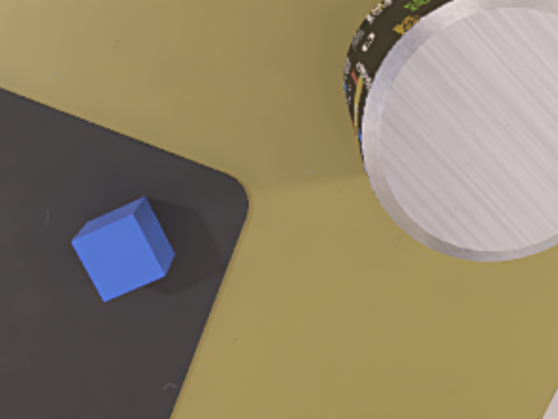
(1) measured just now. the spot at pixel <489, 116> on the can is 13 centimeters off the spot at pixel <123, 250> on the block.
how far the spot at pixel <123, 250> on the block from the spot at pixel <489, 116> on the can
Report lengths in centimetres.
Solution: 13 centimeters.
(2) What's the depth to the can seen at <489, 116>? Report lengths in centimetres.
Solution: Approx. 17.3 centimeters.
